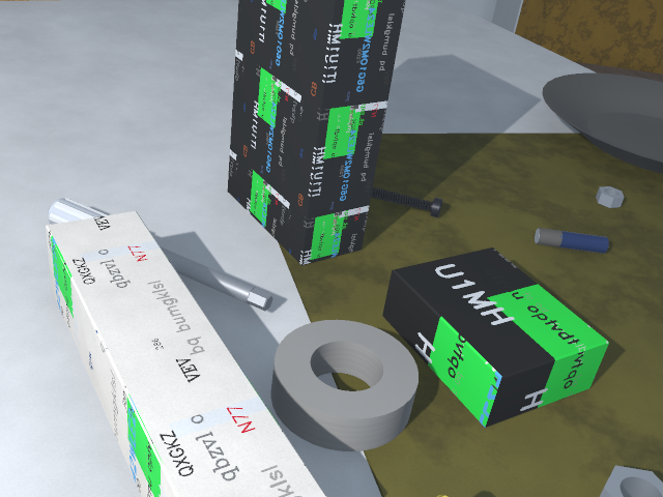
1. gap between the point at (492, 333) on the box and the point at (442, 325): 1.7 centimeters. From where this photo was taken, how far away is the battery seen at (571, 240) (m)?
That's 0.35 metres.
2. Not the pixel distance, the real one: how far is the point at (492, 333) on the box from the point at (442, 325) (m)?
I get 0.017 metres.
